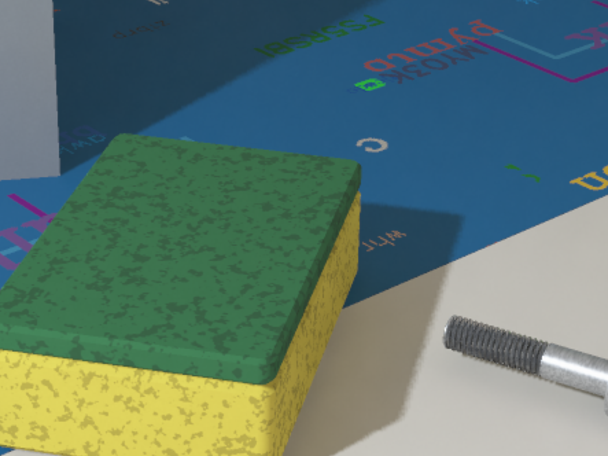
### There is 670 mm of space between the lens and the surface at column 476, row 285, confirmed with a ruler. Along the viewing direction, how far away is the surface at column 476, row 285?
670 mm

